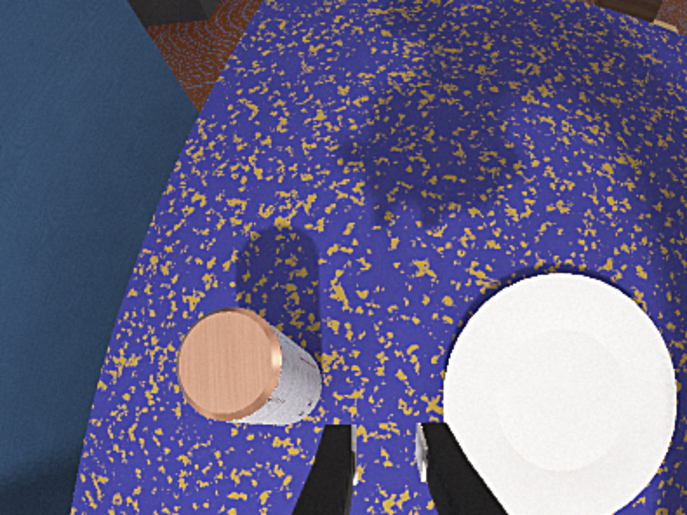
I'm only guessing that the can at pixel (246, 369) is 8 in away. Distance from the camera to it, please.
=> Somewhere near 9 in.
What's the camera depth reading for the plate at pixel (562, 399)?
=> Roughly 12 in from the viewpoint.
